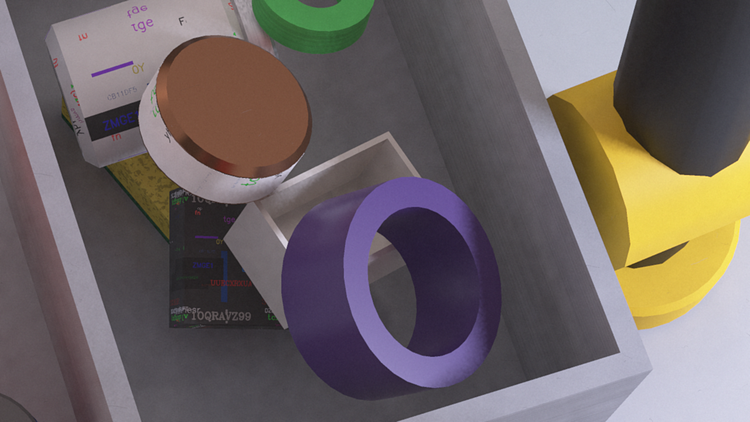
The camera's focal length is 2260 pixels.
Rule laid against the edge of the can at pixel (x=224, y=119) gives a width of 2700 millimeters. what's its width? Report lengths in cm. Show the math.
2700 millimeters can't be right, so I'll go by the picture.
Depth ≈ 113.6 cm
Edges: (158, 69), (290, 170)
Apparent size = √((290 - 158)² + (170 - 69)²) = 166 px
Actual size = depth · apparent size / focal length = 113.6 · 166 / 2260 = 8.3 cm
